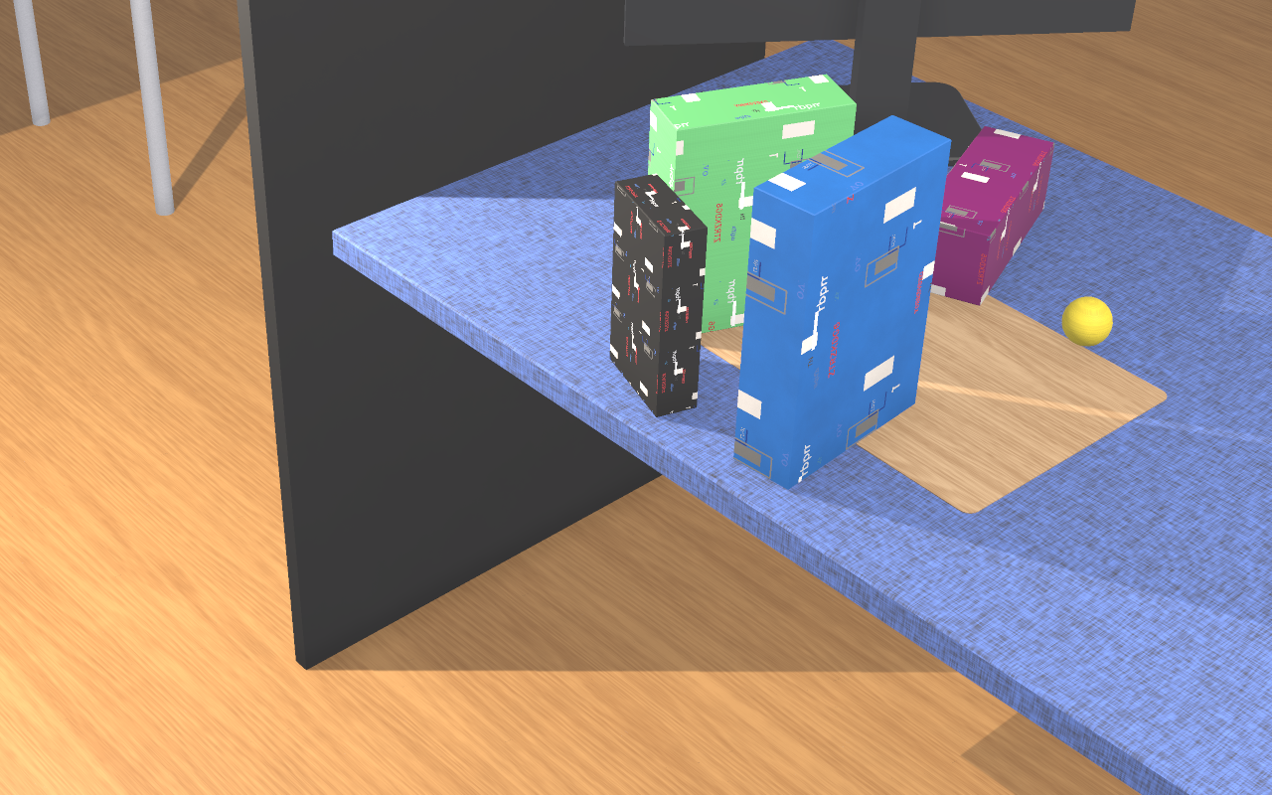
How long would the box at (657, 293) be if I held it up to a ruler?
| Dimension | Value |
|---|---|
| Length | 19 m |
About 19 cm, going by the photo. Is 19 m a typo?
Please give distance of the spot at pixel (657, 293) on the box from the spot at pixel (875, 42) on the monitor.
52 cm.
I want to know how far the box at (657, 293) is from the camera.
155 cm.
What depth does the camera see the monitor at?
194 cm.
